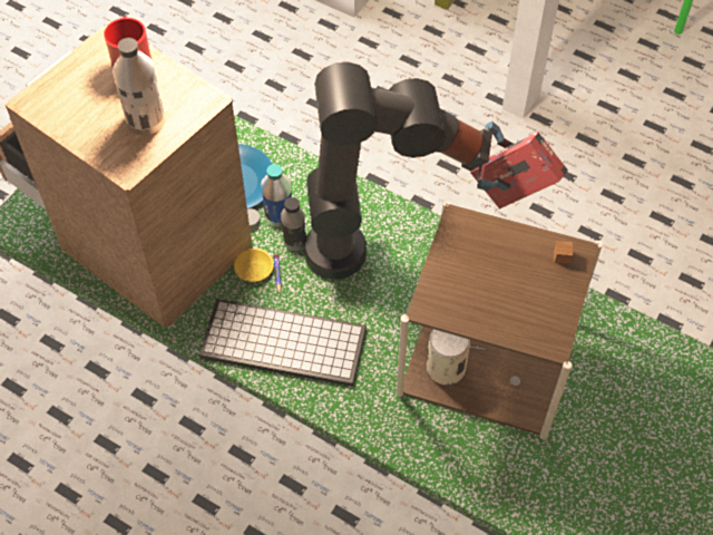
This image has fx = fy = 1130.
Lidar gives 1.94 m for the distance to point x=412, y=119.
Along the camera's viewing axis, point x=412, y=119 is 1.94 m out.
